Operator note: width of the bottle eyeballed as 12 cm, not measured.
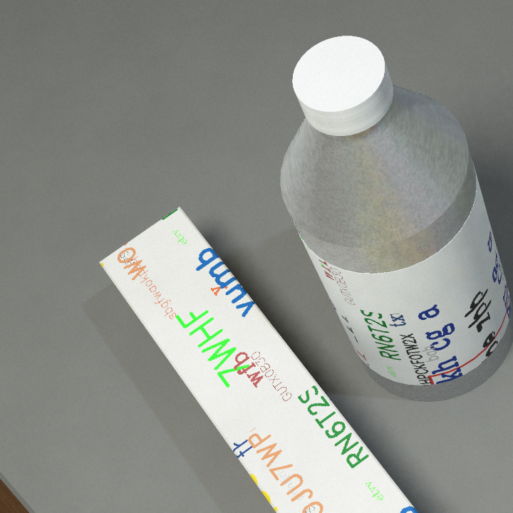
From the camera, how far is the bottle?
About 49.2 cm
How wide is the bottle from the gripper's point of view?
About 6.4 cm
